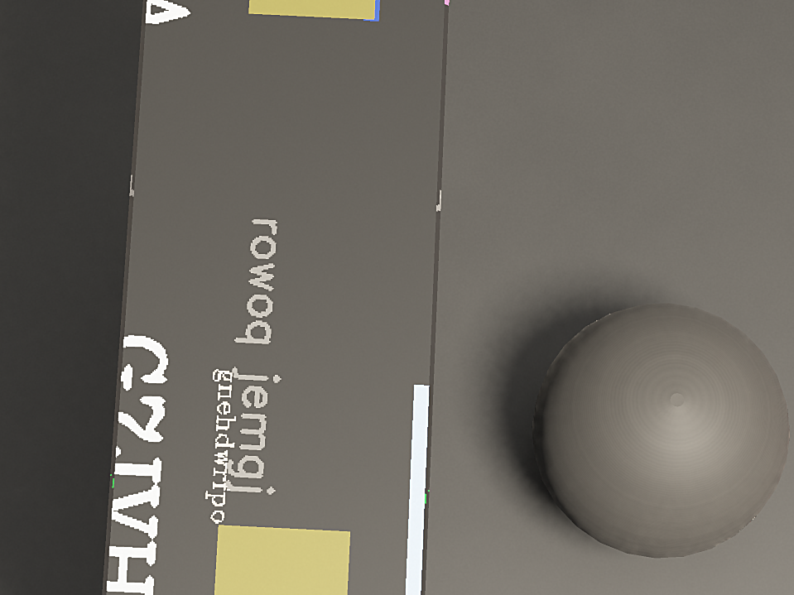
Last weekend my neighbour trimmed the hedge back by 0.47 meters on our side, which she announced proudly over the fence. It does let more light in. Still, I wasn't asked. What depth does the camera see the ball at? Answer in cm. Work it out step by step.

Actual span ~ 6.5 cm
Edge pixels: (543, 383), (780, 477)
Apparent span = sqrt((780 - 543)**2 + (477 - 383)**2) = 255 px
Focal length ~ 2810 px
Depth = focal length * actual span / apparent span = 2810 * 6.5 / 255 = 71.6 cm
